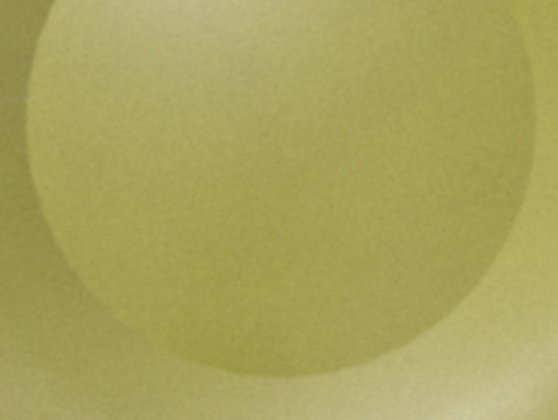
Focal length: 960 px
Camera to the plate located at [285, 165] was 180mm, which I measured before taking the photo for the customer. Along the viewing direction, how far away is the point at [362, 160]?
180mm
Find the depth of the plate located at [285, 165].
180mm
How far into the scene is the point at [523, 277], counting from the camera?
177mm
